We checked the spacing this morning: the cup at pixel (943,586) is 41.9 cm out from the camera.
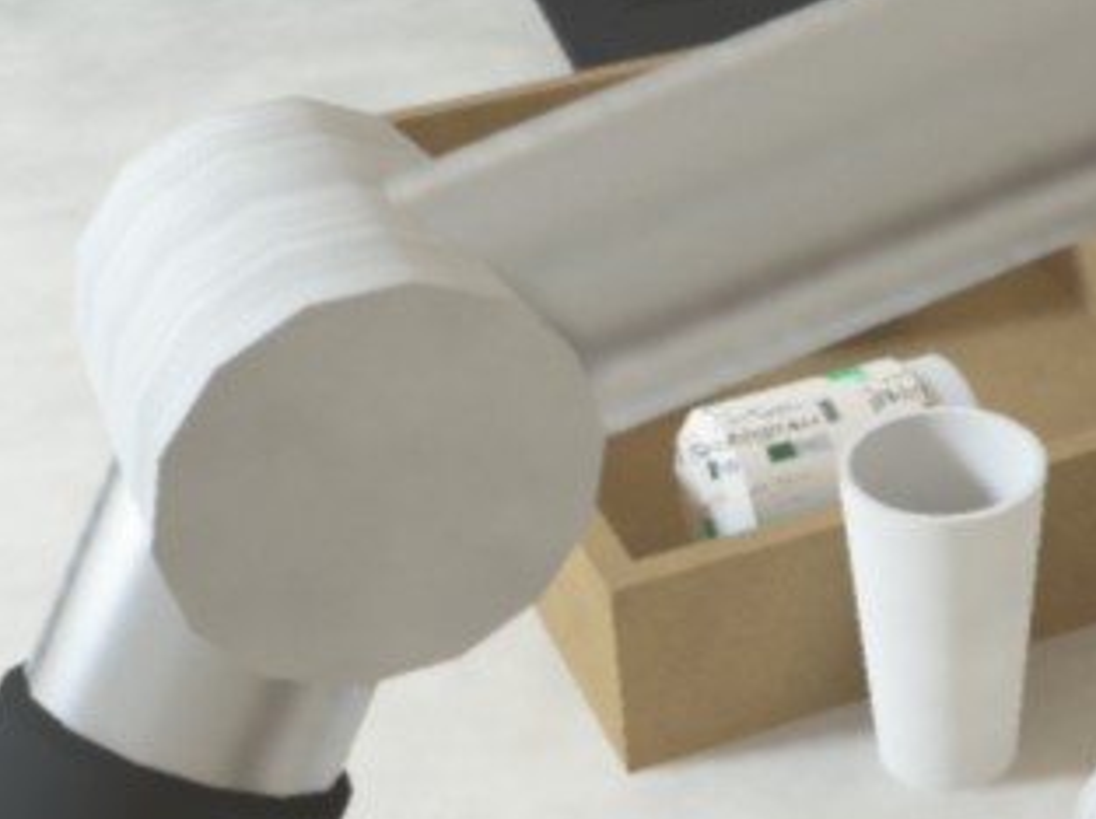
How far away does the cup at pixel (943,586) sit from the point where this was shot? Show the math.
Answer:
Depth = 41.9 cm (from the question)
There's nothing to calculate: the depth is 41.9 cm.
